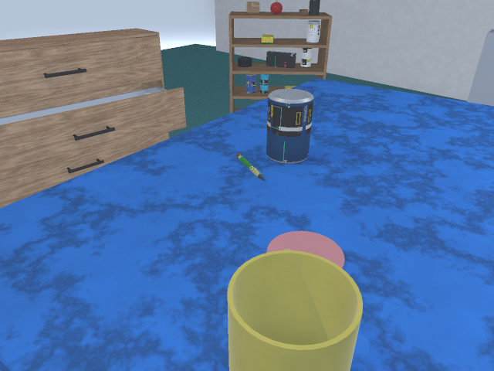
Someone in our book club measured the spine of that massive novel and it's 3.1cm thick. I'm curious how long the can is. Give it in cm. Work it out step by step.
Distance from the camera ≈ 63.1 cm
Endpoints: (288, 163), (291, 89)
Size in pixels = √((291 - 288)² + (163 - 89)²) = 74 px
Focal length ≈ 380 px
Real size = distance from the camera × size in pixels / focal length = 63.1 × 74 / 380 = 12.3 cm
